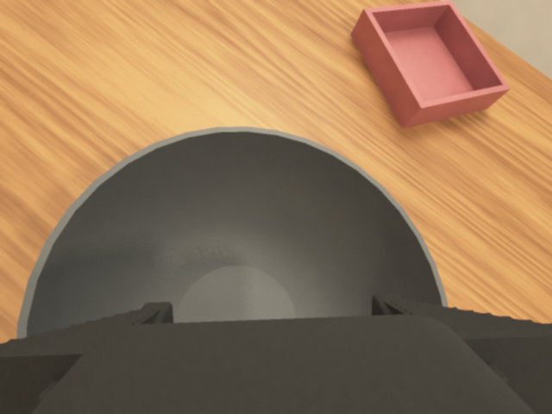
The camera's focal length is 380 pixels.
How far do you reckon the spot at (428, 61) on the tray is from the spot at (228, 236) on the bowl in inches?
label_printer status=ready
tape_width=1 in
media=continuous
9.7 in

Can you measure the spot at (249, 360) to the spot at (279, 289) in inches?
6.8 in

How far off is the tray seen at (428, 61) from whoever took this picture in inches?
13.4 in

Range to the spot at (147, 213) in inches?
7.7 in

